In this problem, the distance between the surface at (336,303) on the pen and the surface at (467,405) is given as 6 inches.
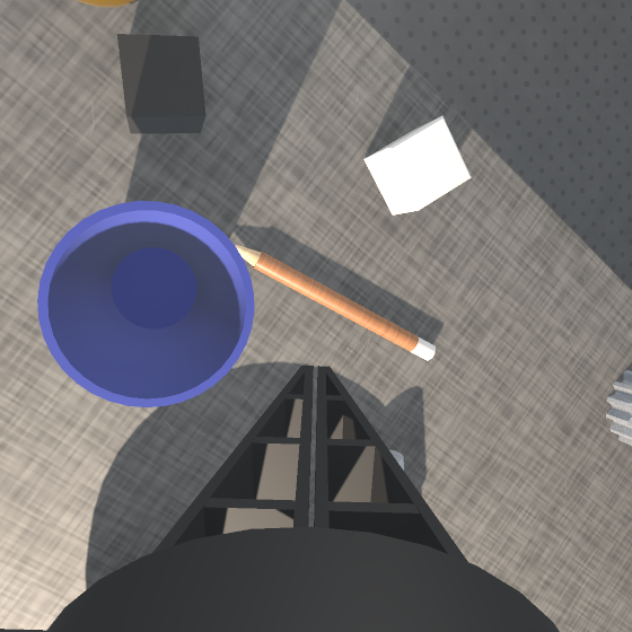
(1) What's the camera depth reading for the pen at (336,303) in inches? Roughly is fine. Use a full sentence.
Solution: The distance from the camera to the pen at (336,303) is 16 inches.
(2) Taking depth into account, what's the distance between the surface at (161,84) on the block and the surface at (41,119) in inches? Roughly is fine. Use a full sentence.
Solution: The vector from the surface at (161,84) on the block to the surface at (41,119) has a length of 4 inches.
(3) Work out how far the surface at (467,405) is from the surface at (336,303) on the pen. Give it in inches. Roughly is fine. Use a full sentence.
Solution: The straight-line distance between the surface at (336,303) on the pen and the surface at (467,405) is 6 inches.
